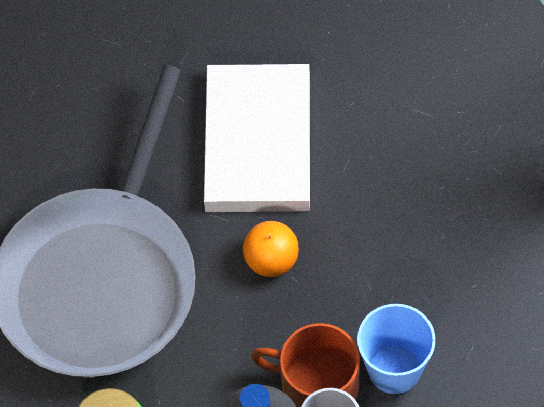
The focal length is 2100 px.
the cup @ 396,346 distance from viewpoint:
245 cm
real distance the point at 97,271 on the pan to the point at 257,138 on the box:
25 cm
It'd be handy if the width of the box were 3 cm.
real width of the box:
13 cm
